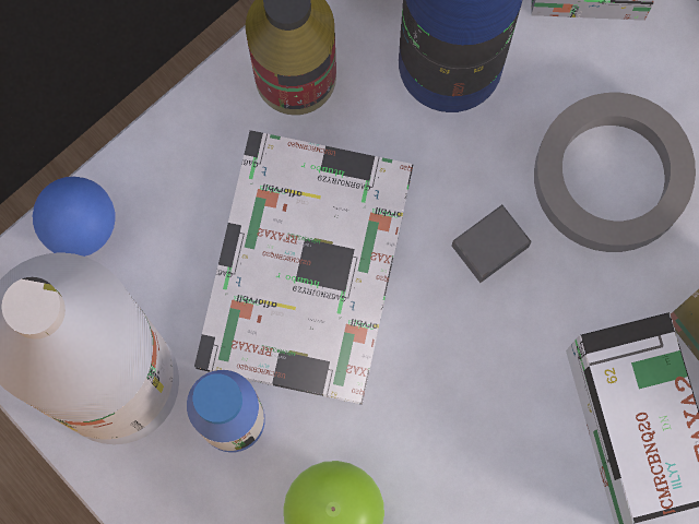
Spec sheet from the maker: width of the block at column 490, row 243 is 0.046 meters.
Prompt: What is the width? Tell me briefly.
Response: The block at column 490, row 243 measures 0.046 meters across.

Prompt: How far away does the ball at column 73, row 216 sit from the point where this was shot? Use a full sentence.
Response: The scene depth at the ball at column 73, row 216 is 1.143 meters.

